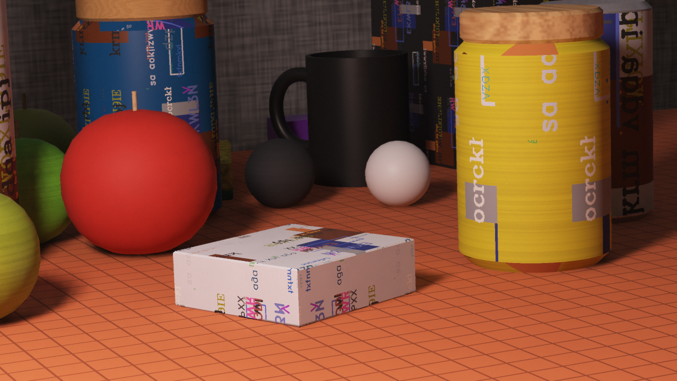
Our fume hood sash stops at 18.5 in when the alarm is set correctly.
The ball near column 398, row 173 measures 1.5 in across.
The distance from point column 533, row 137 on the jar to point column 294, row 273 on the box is 5.9 in.
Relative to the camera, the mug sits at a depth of 43 in.
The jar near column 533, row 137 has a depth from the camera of 31.7 in.
